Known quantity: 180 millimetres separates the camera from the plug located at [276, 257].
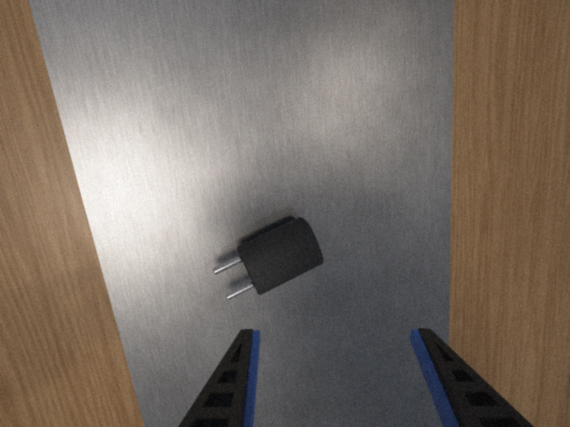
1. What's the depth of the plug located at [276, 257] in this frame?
180 millimetres
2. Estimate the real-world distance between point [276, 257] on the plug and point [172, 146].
75 millimetres
